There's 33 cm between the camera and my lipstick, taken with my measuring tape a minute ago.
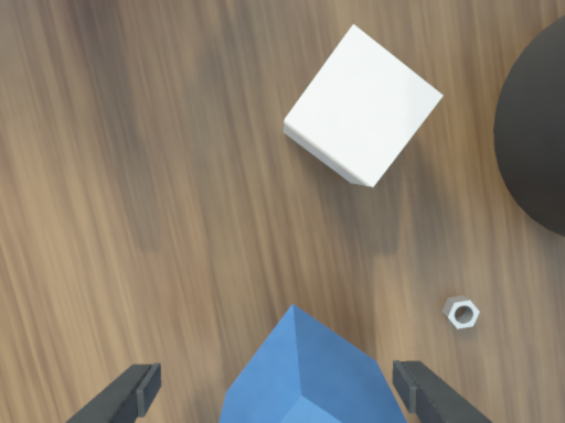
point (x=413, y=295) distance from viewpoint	12.6 cm
